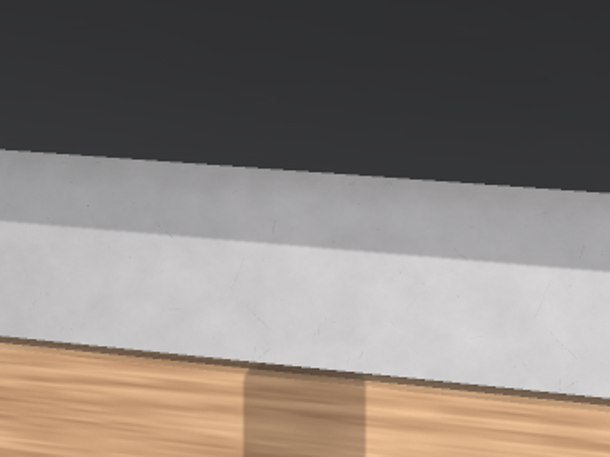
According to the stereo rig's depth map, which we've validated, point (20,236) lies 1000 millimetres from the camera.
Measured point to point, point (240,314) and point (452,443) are 690 millimetres apart.
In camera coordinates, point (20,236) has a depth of 1000 millimetres.
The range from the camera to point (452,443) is 251 millimetres.
